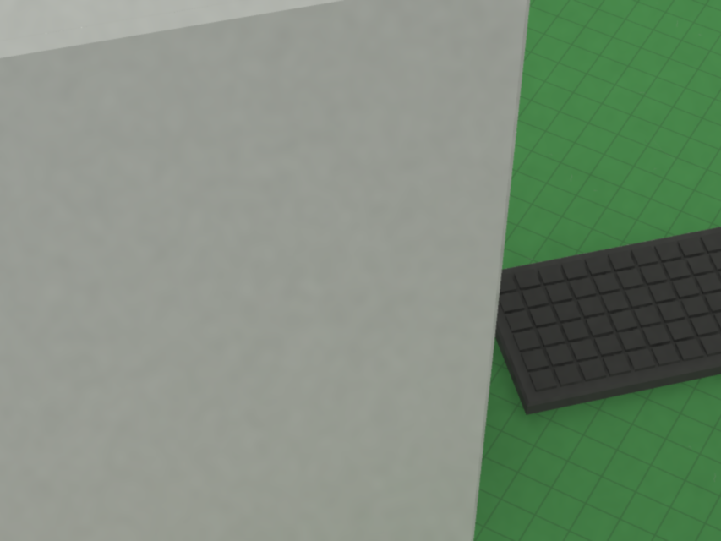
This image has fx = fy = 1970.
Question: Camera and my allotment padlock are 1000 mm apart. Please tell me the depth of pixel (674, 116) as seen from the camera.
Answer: 1637 mm

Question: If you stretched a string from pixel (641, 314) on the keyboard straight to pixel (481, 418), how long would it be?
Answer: 468 mm

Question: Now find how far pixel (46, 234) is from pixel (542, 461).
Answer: 640 mm

